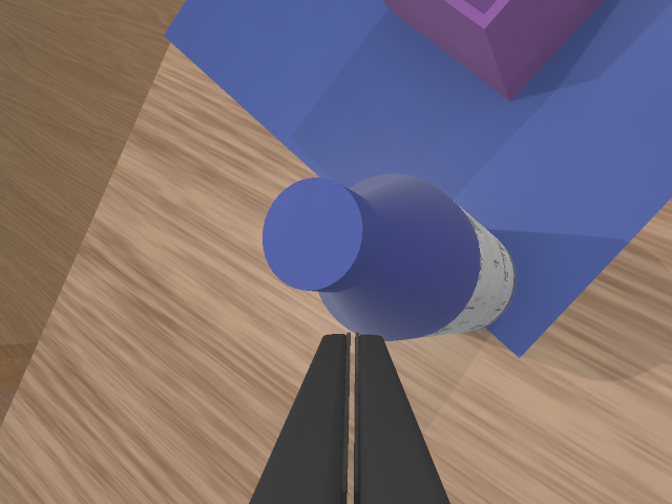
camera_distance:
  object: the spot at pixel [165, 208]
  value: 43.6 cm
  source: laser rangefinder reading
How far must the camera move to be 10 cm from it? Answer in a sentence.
That comes to 33.6 cm.
